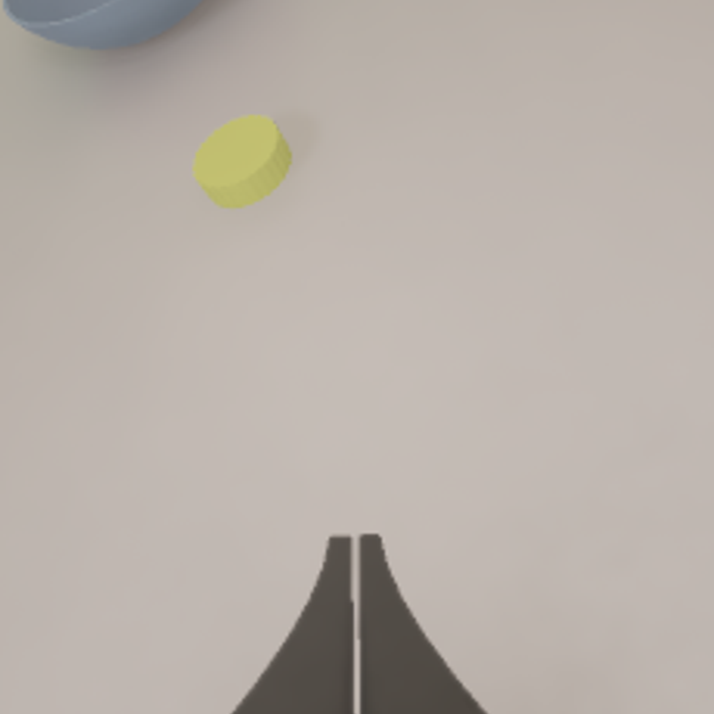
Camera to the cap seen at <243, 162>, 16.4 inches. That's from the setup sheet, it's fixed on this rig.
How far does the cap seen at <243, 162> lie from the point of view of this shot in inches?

16.4 inches.

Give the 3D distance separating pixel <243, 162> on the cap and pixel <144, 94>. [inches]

6 inches.

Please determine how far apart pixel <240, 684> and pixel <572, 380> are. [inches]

6.6 inches.

